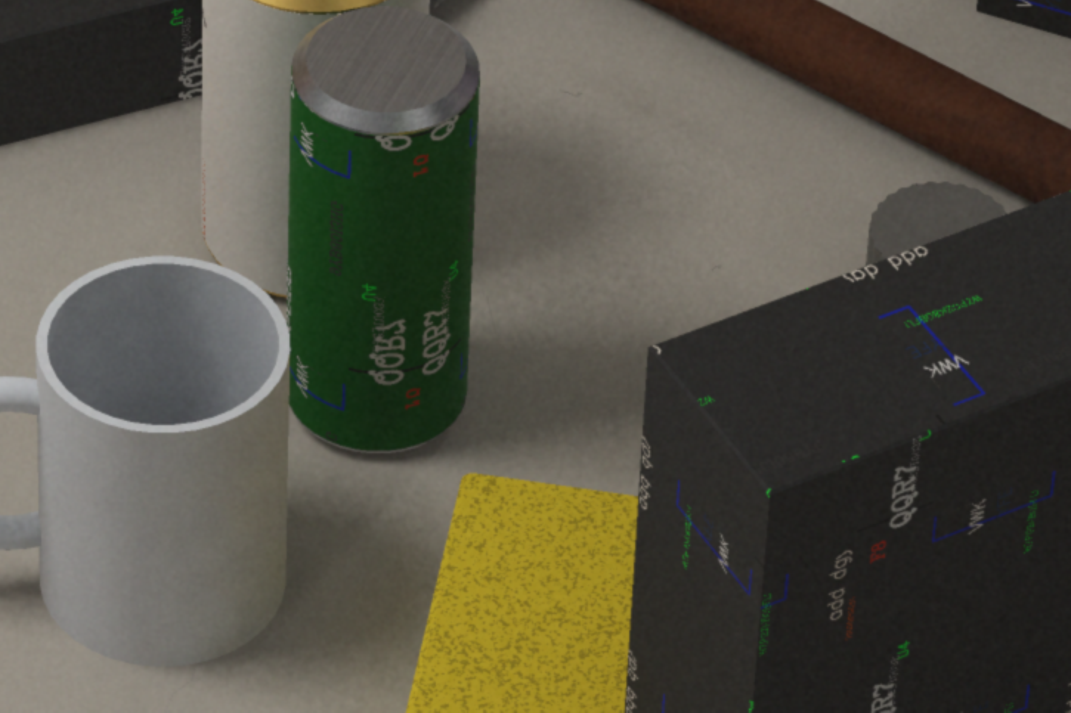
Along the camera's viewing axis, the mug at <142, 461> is 198 centimeters out.
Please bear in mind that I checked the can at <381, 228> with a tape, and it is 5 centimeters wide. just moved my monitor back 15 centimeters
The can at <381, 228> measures 5 centimeters across.
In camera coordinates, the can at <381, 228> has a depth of 192 centimeters.
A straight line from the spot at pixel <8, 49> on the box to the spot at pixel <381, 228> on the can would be 17 centimeters long.
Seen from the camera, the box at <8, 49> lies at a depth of 205 centimeters.
